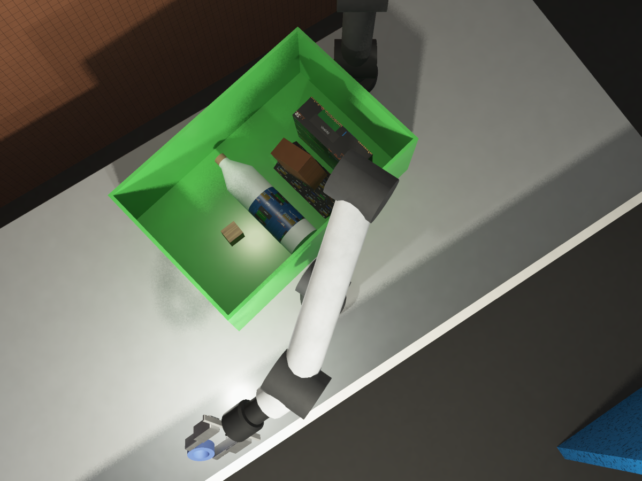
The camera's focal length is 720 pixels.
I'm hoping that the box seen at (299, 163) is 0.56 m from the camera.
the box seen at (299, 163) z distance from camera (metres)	1.67
